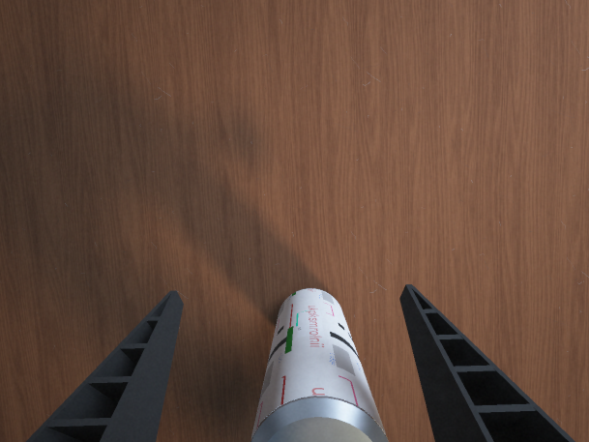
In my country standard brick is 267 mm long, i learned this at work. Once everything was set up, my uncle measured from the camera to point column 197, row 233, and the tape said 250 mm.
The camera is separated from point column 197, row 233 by 250 mm.
